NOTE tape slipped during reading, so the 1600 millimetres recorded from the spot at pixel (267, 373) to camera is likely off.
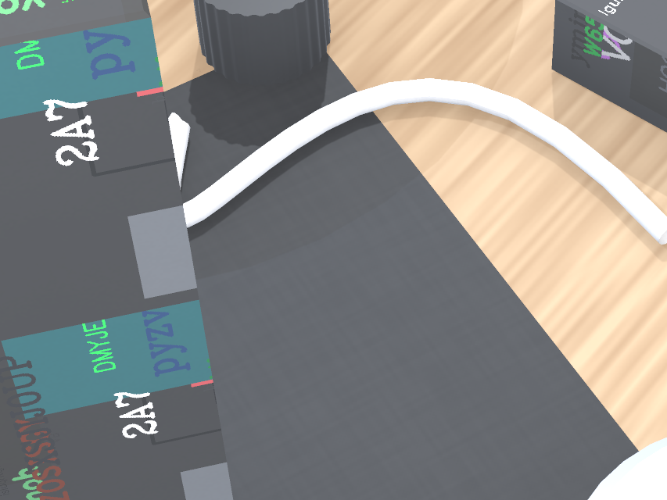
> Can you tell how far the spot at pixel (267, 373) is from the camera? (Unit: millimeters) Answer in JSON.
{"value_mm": 498}
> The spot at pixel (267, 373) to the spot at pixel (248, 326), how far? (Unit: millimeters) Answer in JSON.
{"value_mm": 15}
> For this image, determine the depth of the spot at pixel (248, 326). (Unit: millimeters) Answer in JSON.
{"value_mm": 507}
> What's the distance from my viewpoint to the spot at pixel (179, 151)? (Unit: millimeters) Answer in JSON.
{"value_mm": 535}
